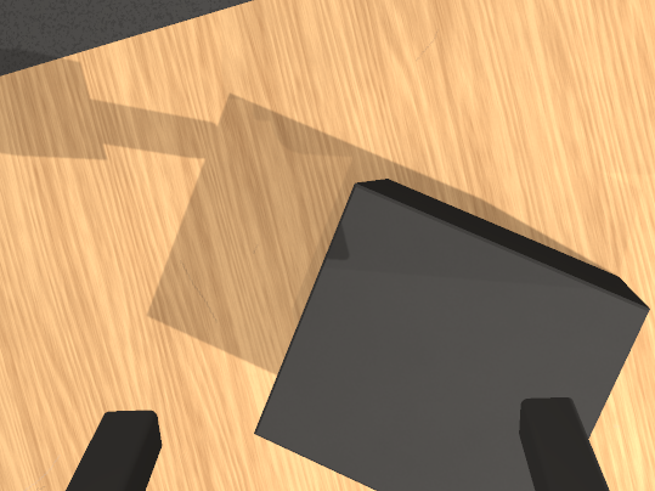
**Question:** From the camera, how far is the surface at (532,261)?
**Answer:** 20.2 cm

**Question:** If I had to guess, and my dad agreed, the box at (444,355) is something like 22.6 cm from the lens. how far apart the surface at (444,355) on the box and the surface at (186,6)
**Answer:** 15.5 cm

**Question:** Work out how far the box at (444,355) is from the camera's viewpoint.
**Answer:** 21 cm

